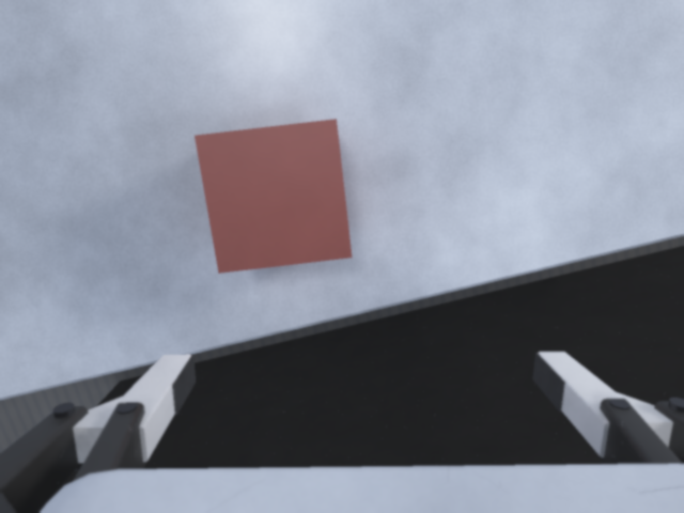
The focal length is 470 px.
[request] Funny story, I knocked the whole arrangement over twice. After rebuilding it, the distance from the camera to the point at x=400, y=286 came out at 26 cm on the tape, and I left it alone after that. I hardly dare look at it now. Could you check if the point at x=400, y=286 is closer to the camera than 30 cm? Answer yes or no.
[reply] Yes
